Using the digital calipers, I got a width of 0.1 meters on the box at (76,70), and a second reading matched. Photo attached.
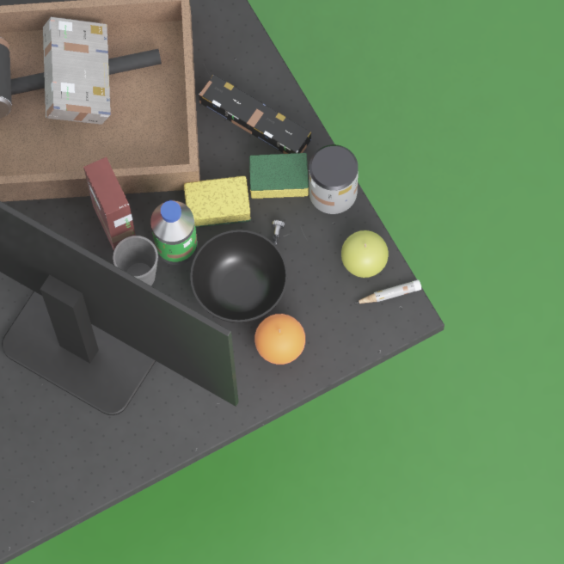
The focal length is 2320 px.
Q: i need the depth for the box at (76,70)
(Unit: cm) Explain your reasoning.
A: Physical span = 10.0 cm (given)
Opposite edges: (45, 71), (107, 69)
Span in the image = √((107 - 45)² + (71 - 69)²) = 62 px
Distance = focal length · physical span / span in the image = 2320 · 10.0 / 62 = 374.2 cm
